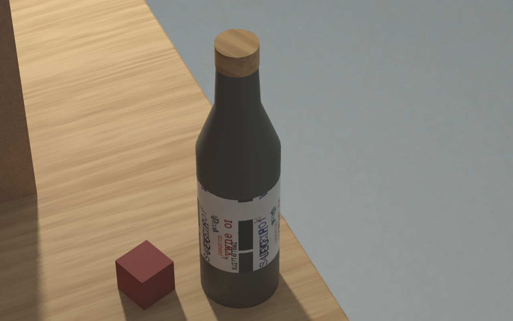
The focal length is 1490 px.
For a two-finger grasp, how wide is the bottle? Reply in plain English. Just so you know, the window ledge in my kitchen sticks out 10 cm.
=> My estimate is 6 cm.
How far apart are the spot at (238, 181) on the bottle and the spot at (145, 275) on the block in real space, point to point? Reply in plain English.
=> About 12 cm apart.
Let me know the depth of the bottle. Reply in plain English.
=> About 102 cm from the camera.
